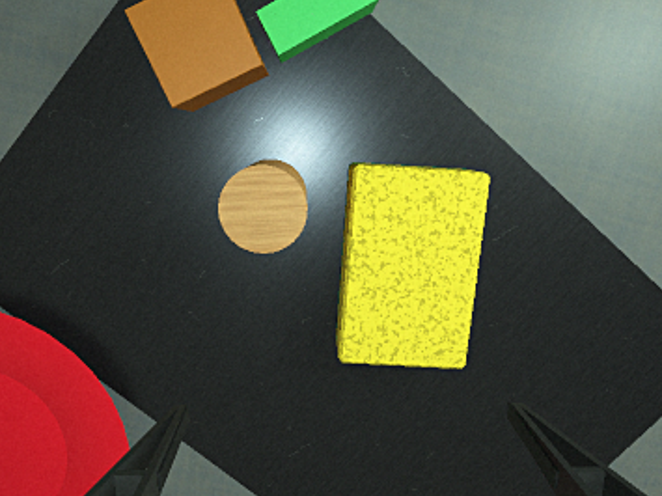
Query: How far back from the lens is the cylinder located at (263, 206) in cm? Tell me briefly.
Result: Around 25.6 centimeters.
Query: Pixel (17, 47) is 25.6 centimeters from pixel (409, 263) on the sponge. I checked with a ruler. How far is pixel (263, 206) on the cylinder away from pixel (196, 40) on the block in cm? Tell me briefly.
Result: Straight line: 8.6 centimeters.
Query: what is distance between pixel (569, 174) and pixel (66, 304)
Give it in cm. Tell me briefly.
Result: Straight line: 32.4 centimeters.
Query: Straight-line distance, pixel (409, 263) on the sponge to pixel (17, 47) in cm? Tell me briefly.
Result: According to the information above, 25.6 centimeters.
